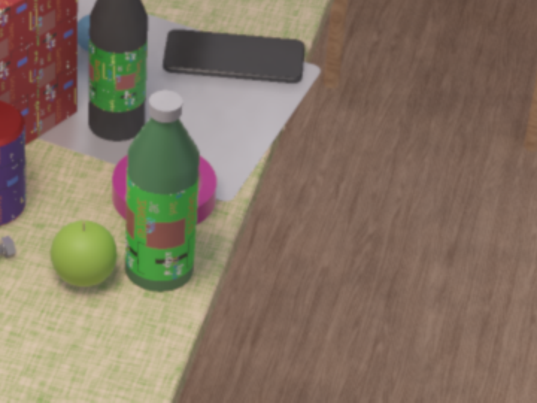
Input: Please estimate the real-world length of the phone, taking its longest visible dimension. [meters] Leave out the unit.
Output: 0.15
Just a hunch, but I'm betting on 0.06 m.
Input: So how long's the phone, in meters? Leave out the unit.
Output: 0.15
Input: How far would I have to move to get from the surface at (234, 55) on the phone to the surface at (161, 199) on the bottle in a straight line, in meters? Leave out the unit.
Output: 0.39
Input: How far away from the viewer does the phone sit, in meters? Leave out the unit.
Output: 2.14
